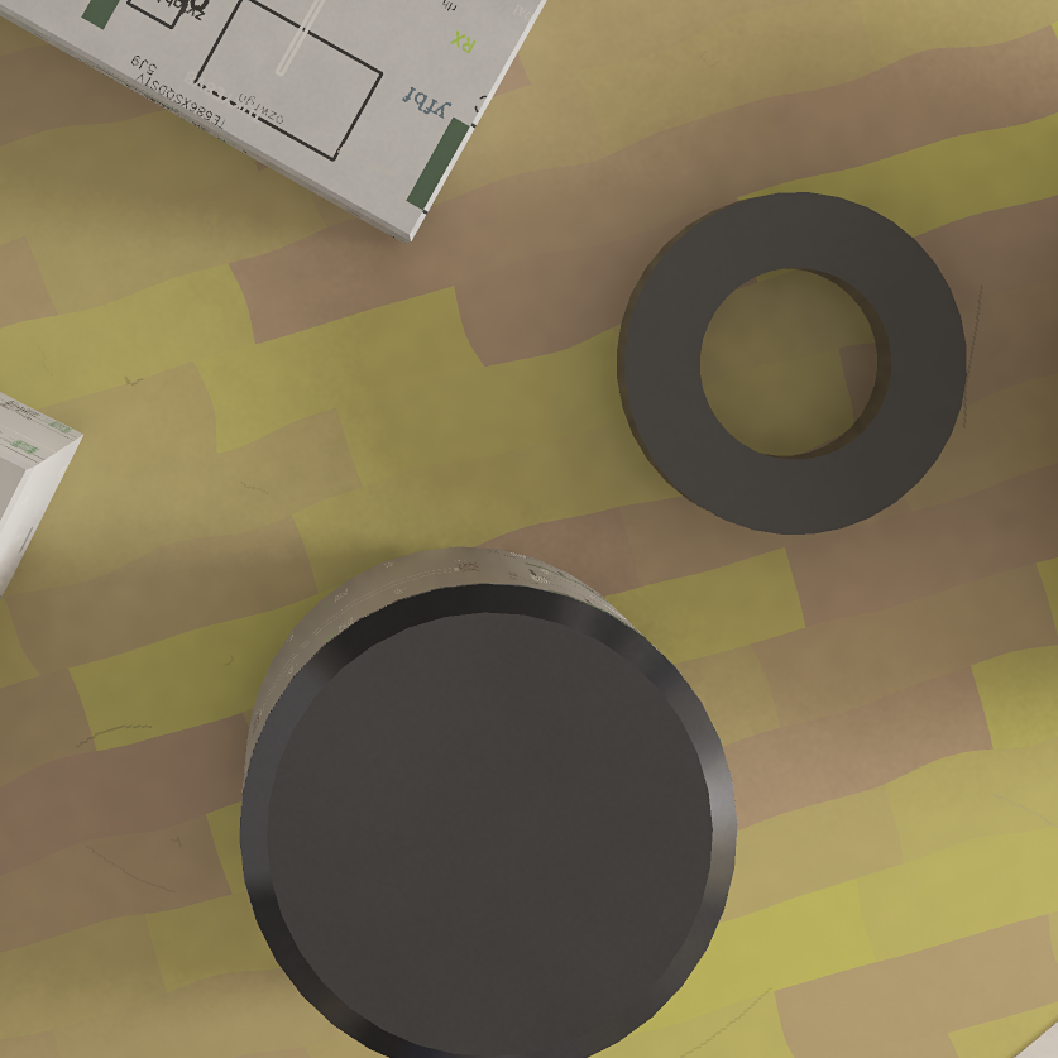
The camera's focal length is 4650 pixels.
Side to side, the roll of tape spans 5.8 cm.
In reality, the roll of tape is 5.8 cm wide.
